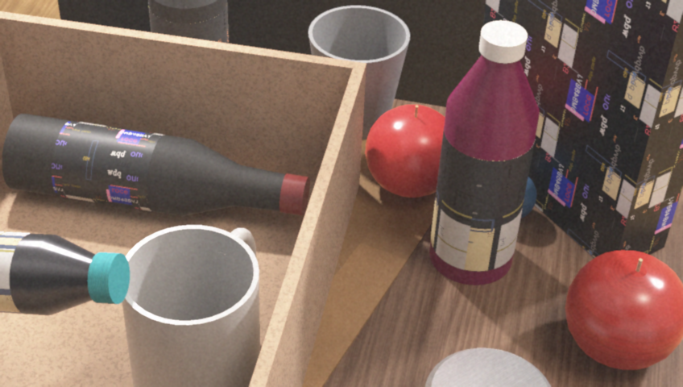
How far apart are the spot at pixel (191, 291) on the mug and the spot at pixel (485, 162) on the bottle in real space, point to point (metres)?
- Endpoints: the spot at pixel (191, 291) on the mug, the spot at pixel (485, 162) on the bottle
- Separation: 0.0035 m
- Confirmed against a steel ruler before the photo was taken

0.0035 m can't be right. It looks like about 0.217 m.

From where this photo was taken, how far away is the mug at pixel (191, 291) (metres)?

0.778 m

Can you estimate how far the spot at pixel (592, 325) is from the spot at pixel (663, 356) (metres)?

0.055 m

